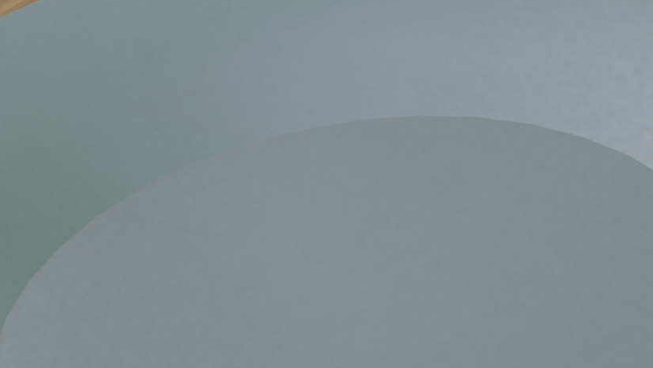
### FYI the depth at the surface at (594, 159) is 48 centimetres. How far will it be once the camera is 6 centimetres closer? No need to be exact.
It works out to 42 centimetres.

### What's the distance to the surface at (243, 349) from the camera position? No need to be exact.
45 centimetres from the camera.

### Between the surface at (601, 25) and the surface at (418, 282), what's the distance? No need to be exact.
I get 7 centimetres.

